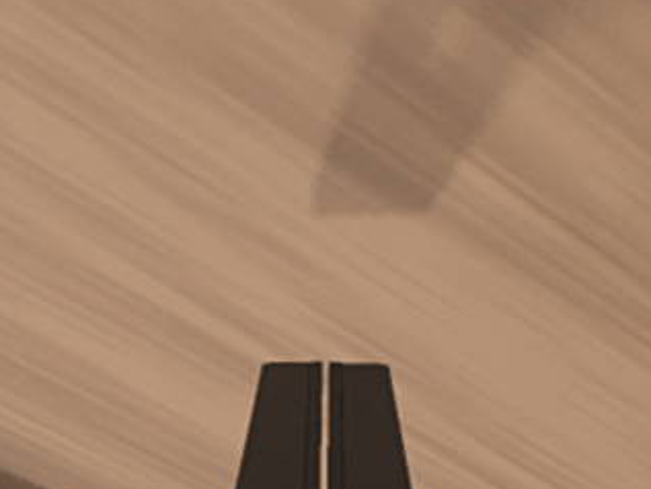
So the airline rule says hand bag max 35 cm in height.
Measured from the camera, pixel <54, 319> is 14.4 cm away.
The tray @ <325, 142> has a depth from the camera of 13.1 cm.
